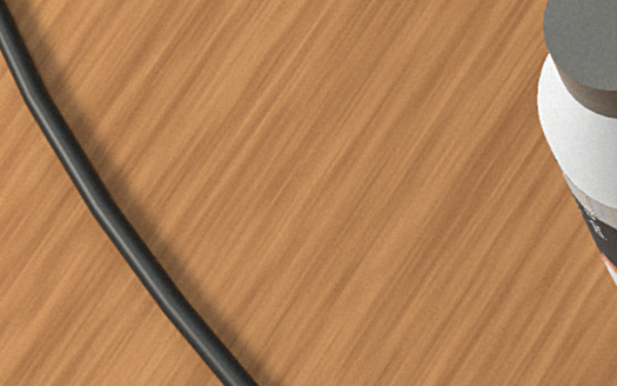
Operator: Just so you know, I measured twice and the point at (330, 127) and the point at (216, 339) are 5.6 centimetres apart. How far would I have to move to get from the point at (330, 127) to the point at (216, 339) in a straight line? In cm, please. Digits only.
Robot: 5.6
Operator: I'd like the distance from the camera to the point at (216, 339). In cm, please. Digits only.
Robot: 74.7
